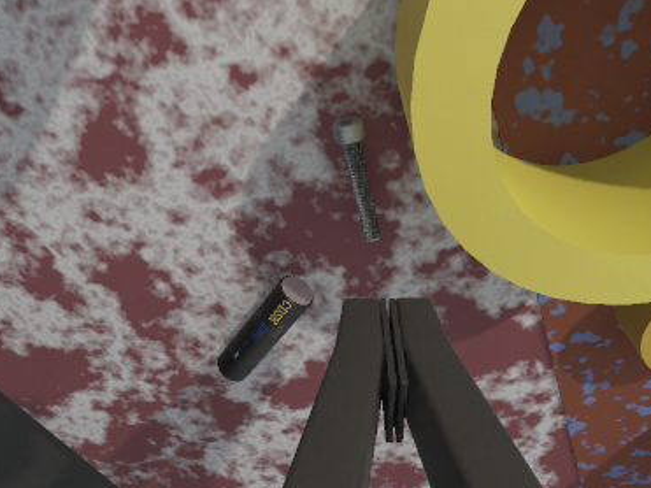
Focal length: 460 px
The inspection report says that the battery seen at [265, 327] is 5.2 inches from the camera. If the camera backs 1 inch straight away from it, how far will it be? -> 6.2 inches
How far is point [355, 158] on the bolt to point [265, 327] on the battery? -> 2.2 inches
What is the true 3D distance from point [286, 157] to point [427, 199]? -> 1.5 inches
